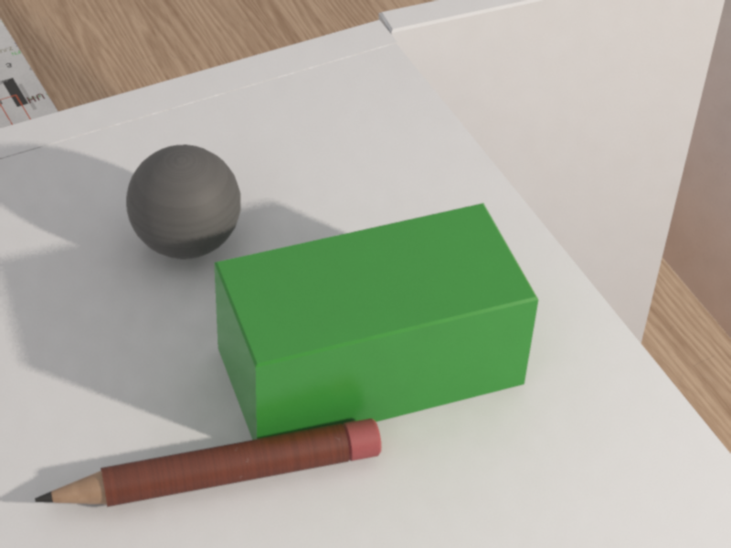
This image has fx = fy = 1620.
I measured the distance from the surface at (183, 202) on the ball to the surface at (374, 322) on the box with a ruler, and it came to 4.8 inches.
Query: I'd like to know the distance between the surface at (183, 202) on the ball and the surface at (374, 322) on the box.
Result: 4.8 inches
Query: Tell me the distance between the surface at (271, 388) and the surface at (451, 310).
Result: 3.3 inches
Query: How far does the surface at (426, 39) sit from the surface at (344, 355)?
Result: 12.1 inches
